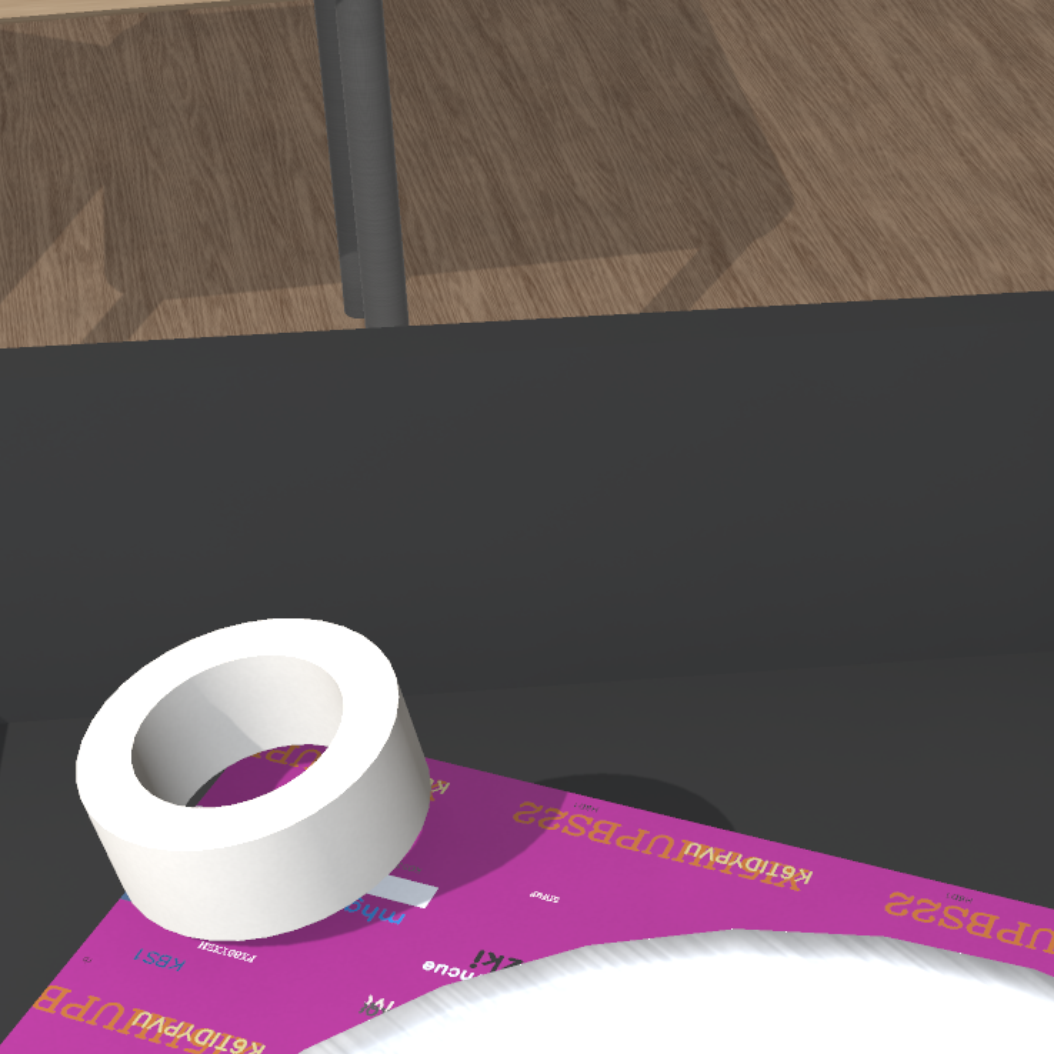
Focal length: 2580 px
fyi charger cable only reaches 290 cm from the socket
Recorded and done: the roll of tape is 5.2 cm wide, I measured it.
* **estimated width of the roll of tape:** 5.2 cm.
